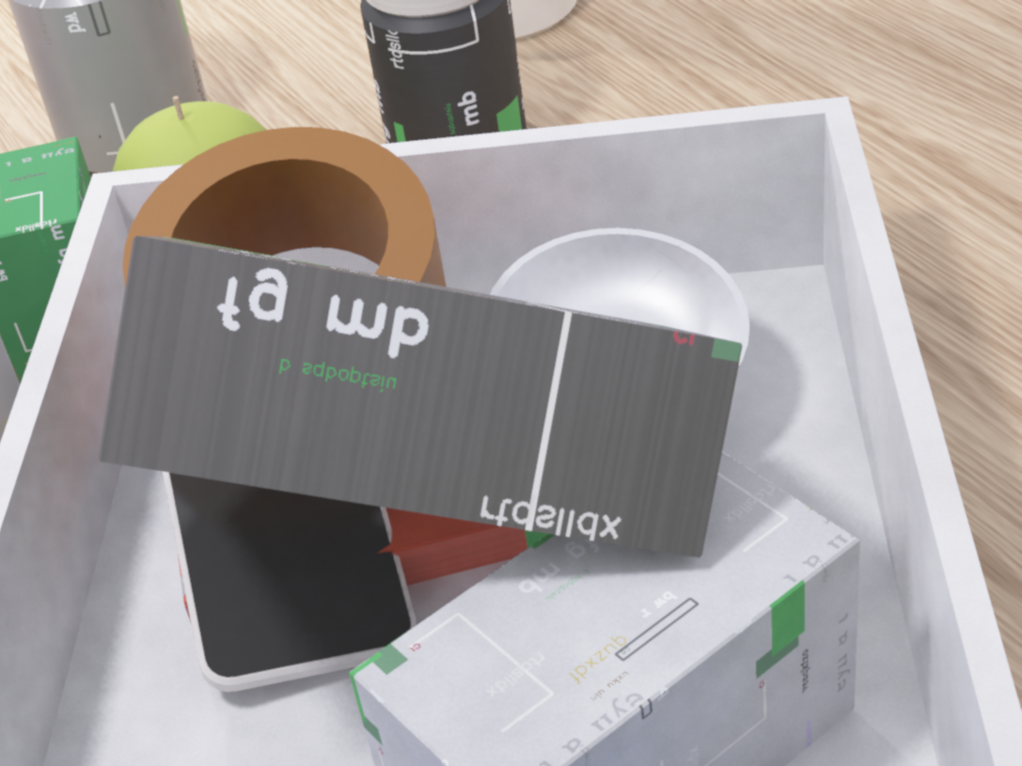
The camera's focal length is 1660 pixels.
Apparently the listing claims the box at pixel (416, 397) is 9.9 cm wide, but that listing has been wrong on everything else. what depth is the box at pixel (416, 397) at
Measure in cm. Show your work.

Real span ≈ 6.1 cm
Endpoints: (402, 510), (438, 286)
Span in the image = √((438 - 402)² + (510 - 286)²) = 227 px
Depth = focal length × real span / span in the image = 1660 × 6.1 / 227 = 44.6 cm
